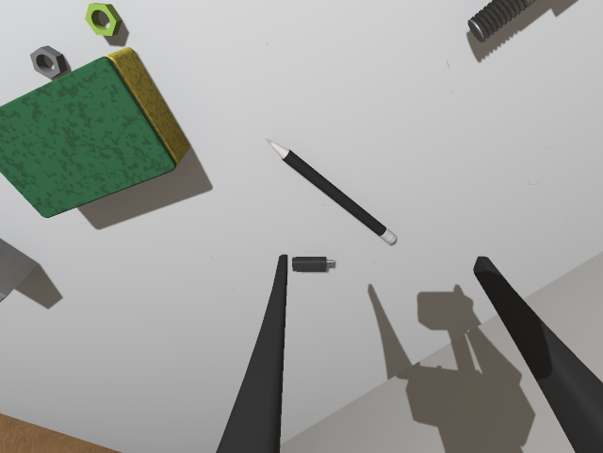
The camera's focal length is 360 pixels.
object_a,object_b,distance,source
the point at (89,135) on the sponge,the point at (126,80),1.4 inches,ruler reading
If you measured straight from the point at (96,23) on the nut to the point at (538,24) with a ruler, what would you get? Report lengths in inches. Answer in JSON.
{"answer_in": 8.7}
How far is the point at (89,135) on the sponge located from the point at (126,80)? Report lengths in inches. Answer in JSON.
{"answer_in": 1.4}
